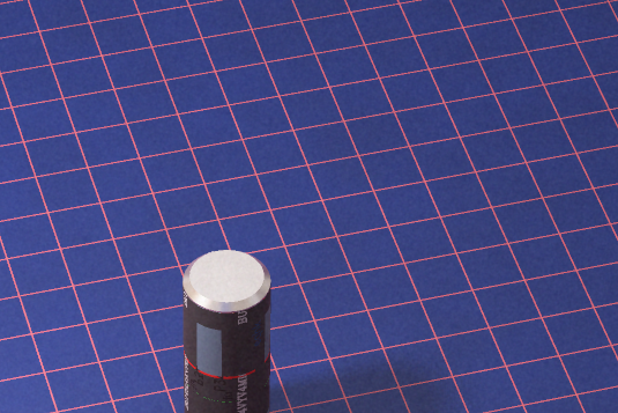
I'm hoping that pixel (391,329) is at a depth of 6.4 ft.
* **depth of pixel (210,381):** 8.4 ft
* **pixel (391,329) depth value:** 8.8 ft
